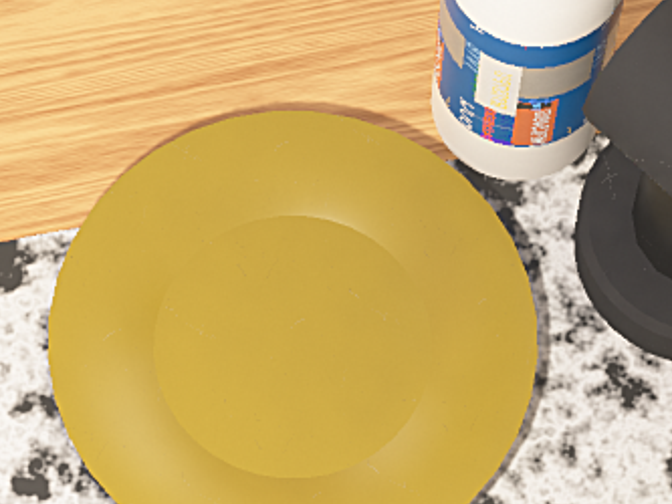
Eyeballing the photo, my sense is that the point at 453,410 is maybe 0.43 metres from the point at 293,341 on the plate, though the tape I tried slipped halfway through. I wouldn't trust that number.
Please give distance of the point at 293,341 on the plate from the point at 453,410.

approx. 0.08 metres

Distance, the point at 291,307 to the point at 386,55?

approx. 0.13 metres

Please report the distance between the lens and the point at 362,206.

approx. 1.85 metres

